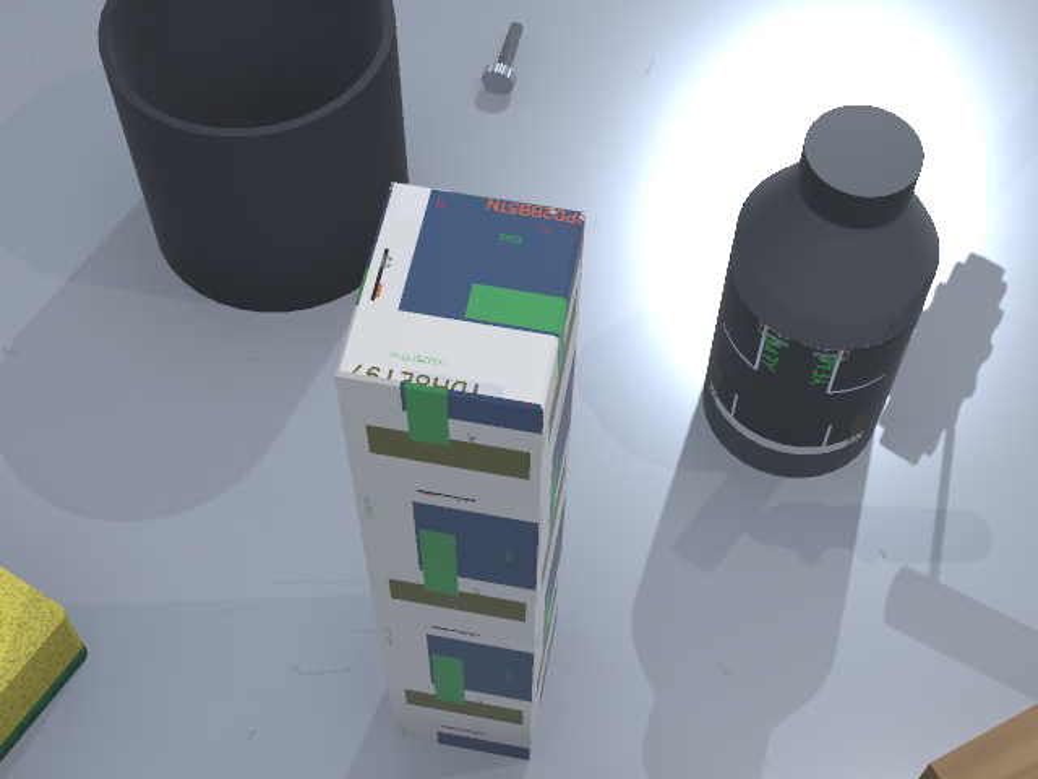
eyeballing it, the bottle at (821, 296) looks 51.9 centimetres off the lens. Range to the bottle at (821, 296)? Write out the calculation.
Actual size ≈ 5.4 cm
Endpoints: (730, 254), (916, 326)
Size in the image = √((916 − 730)² + (326 − 254)²) = 199 px
Focal length ≈ 1600 px
Depth = focal length × actual size ÷ size in the image = 1600 × 5.4 ÷ 199 = 43.4 cm
